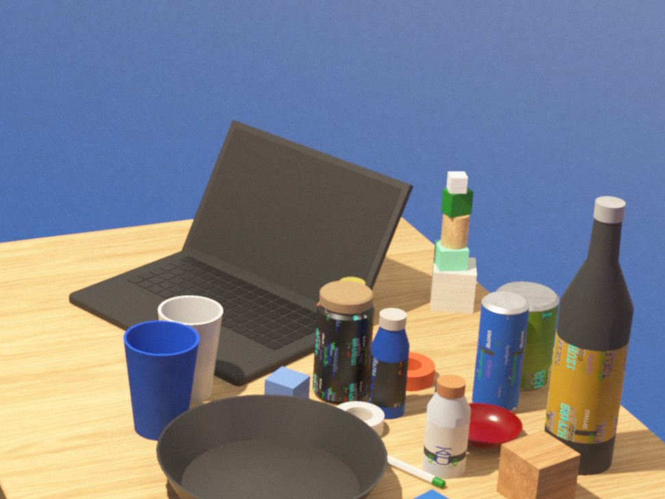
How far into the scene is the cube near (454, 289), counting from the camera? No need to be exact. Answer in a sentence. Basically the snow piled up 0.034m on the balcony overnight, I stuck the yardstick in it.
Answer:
It's roughly 2.1m from the lens.
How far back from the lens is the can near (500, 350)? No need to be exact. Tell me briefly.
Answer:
1.9m, roughly.
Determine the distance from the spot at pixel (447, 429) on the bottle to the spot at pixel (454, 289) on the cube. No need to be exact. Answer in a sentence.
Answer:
They're about 0.4m apart.
